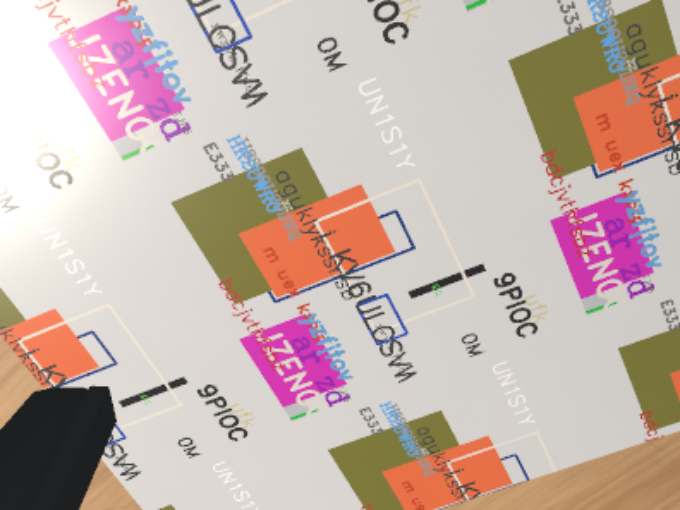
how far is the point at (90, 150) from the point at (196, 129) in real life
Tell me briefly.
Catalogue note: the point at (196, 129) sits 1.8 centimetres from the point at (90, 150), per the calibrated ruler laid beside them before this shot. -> No need to estimate: it's 1.8 centimetres.
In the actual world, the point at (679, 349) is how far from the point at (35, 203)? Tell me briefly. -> It comes to 11.9 centimetres.
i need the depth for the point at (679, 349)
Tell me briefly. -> 15.2 centimetres from the camera.
